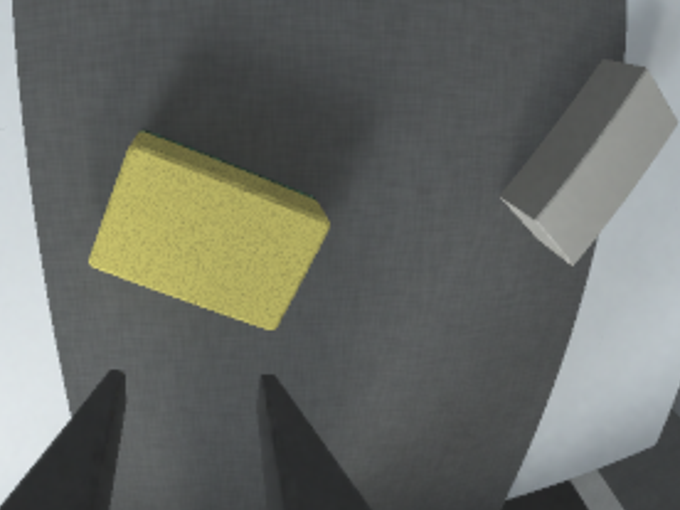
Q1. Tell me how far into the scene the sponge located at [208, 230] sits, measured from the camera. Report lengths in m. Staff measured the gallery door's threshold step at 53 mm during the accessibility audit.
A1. ~0.254 m.

